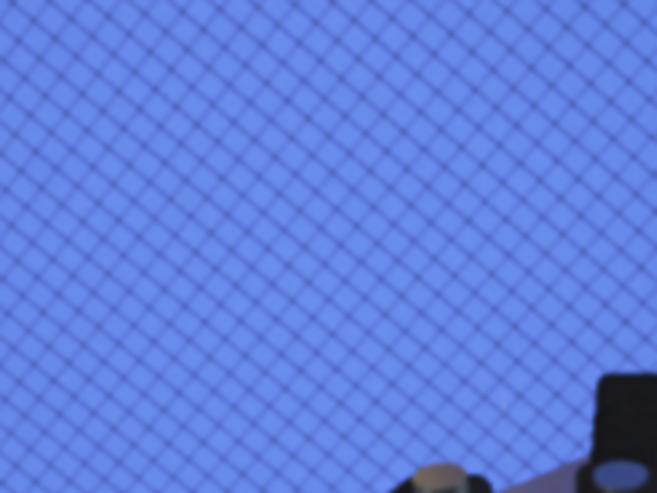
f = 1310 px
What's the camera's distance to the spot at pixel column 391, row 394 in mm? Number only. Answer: 463
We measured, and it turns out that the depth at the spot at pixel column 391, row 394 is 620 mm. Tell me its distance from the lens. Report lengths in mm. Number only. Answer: 620
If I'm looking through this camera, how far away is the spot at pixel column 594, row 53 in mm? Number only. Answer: 550
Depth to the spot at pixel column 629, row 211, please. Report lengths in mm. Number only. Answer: 566
